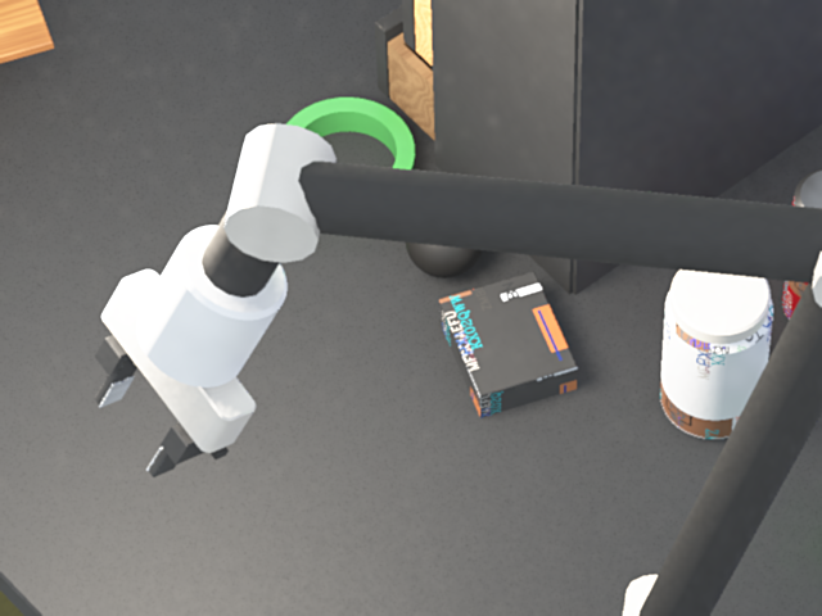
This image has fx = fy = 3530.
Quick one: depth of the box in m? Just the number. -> 2.47
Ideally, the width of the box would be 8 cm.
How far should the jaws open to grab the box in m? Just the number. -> 0.07
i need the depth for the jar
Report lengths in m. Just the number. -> 2.36
